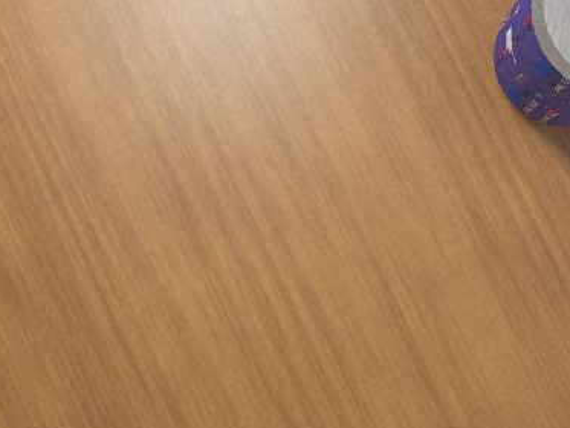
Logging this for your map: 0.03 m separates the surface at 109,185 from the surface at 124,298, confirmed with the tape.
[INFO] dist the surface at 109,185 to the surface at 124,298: 0.03 m
